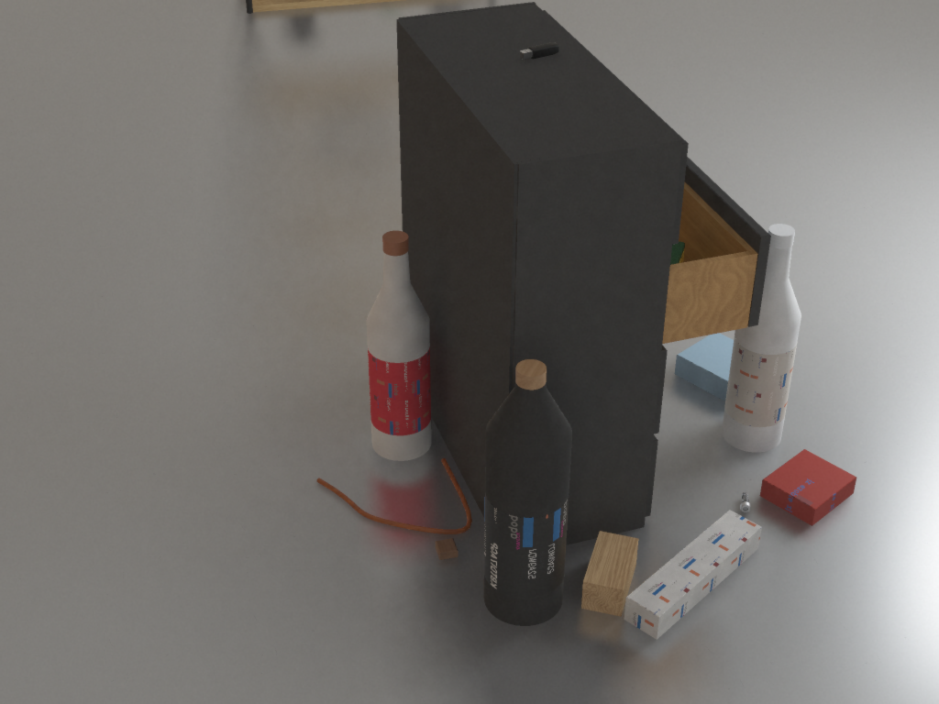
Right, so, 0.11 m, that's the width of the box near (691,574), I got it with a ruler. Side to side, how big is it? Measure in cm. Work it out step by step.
Actual size ≈ 11.0 cm (from the question)
There's nothing to calculate: the width is 11.0 cm.
